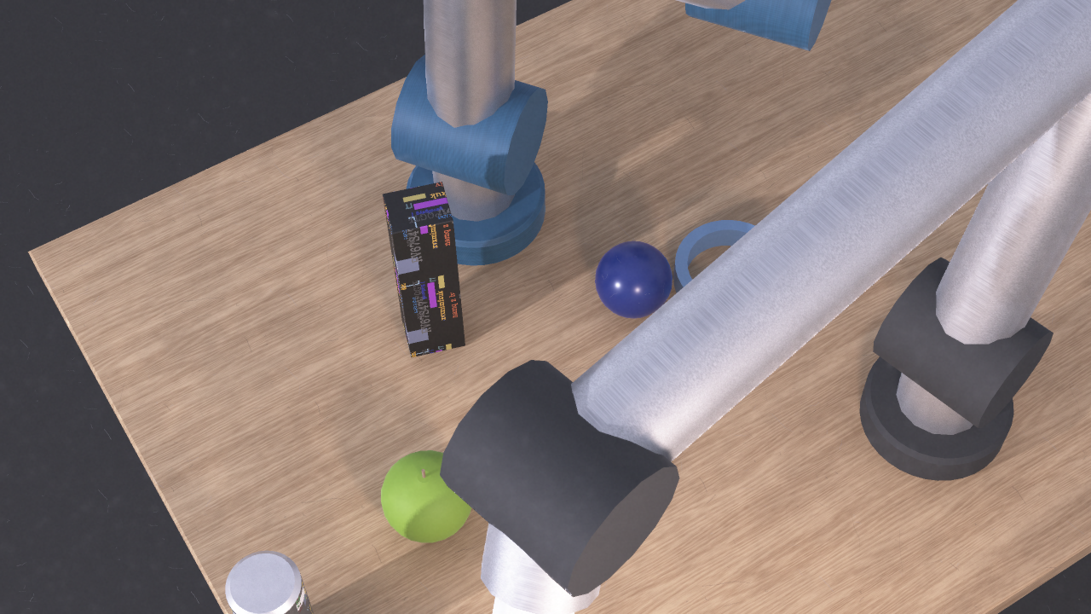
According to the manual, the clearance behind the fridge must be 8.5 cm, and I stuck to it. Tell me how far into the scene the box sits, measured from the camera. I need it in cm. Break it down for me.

Actual size ≈ 5.0 cm
Endpoints: (394, 274), (457, 264)
Size in pixels = sqrt((457 - 394)^2 + (274 - 264)^2) = 64 px
Focal length ≈ 1560 px
Distance = focal length * actual size / size in pixels = 1560 * 5.0 / 64 = 121.9 cm
